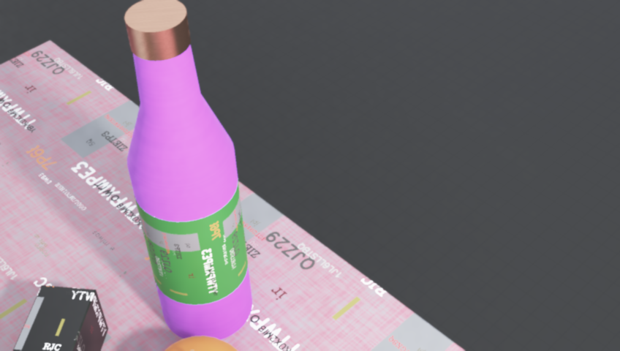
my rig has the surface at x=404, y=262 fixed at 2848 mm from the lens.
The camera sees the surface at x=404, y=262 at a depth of 2848 mm.
